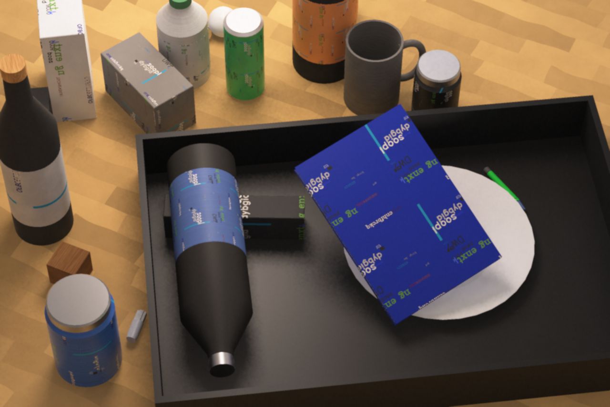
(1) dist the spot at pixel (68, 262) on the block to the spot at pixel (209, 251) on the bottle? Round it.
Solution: 0.2 meters
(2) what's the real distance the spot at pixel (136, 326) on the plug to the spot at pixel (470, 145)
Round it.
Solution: 0.5 meters
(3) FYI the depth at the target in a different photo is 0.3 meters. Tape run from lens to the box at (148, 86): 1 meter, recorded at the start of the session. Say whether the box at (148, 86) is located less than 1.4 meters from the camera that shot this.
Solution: yes
